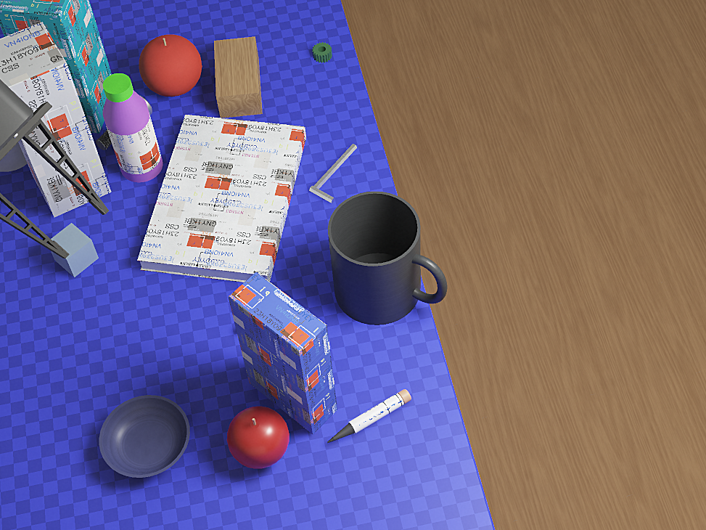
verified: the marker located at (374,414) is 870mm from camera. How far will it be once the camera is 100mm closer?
It works out to 770mm.
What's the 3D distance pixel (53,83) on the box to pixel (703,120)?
I get 1145mm.
